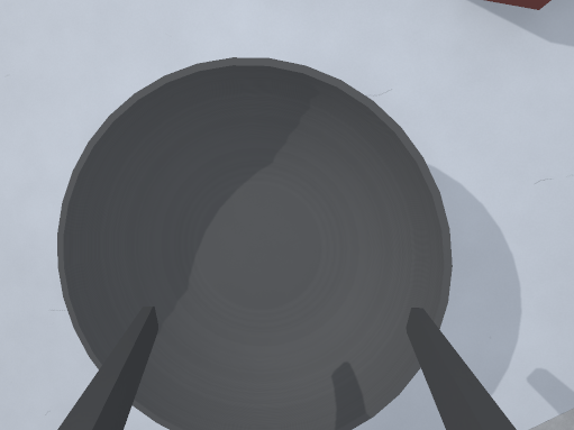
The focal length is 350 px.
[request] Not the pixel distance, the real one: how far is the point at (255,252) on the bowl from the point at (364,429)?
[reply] Somewhere around 4.6 inches.
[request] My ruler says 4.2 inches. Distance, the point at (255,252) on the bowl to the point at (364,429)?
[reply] Straight line: 4.2 inches.
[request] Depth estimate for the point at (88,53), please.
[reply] The depth is 6.8 inches.
